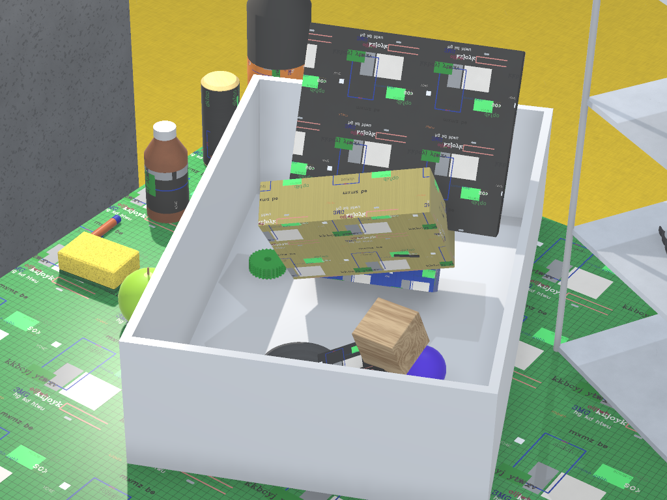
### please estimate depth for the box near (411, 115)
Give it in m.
Roughly 2 metres.

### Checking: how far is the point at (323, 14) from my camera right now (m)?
Roughly 4.6 metres.

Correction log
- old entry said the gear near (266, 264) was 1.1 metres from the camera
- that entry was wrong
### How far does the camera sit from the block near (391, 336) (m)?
Roughly 1.9 metres.

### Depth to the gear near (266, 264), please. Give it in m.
Roughly 2.2 metres.

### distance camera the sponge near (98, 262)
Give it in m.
Roughly 2.2 metres.

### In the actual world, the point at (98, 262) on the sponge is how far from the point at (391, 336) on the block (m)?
Roughly 0.5 metres.

